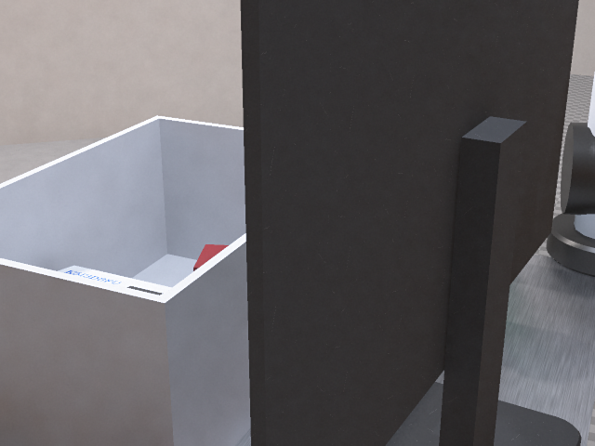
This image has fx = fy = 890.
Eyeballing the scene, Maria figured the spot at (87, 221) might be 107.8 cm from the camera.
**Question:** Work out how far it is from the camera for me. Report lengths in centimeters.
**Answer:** 90.5 cm

